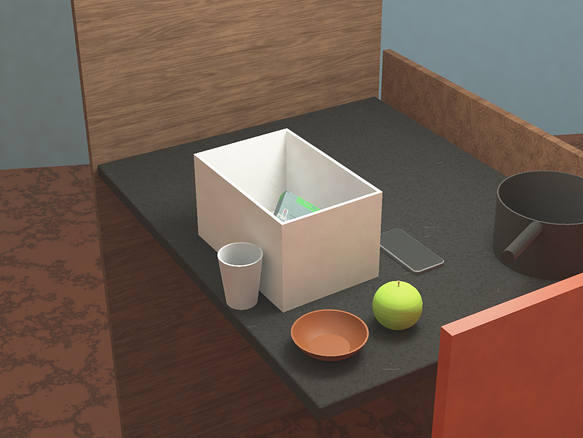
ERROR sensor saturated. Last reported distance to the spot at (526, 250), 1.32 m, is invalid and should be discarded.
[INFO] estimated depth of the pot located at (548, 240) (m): 1.73
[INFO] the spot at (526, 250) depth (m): 1.76
